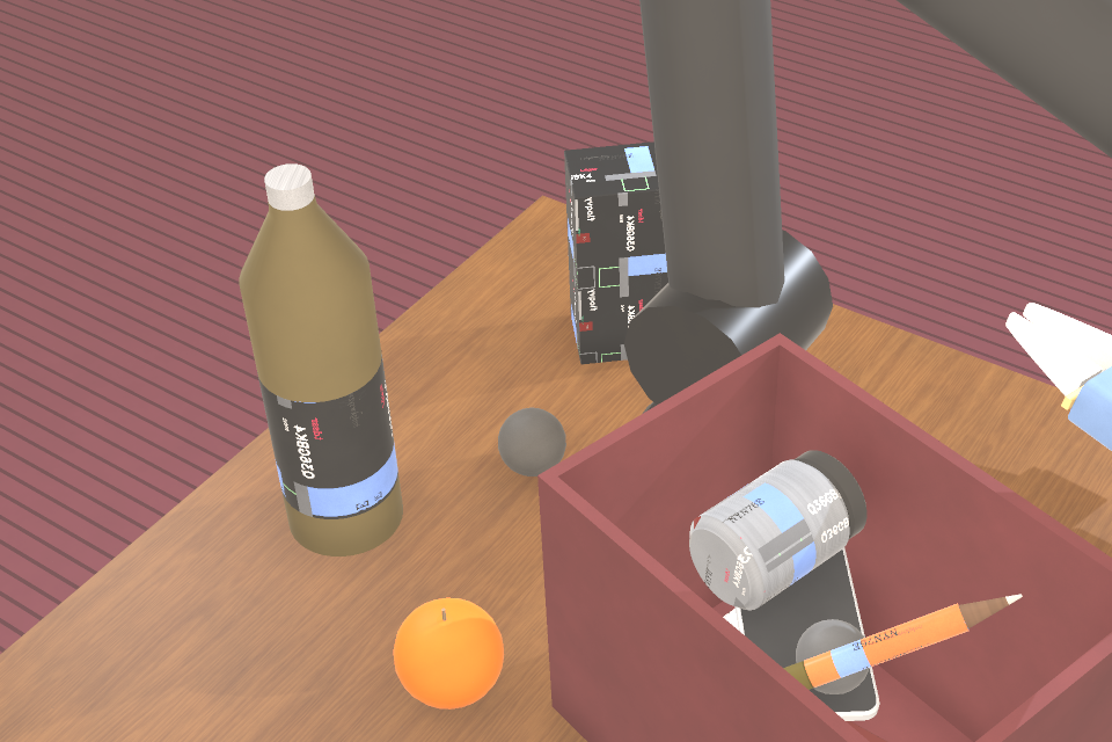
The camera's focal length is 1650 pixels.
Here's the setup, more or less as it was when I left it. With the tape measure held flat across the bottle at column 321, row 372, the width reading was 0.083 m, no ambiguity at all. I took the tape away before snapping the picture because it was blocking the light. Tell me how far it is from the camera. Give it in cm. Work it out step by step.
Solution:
True size: about 8.3 cm, as given
Edge pixels: (257, 370), (380, 349)
Size in the image = sqrt((380 - 257)^2 + (370 - 349)^2) = 125 px
Depth = focal length * true size / size in the image = 1650 * 8.3 / 125 = 109.6 cm
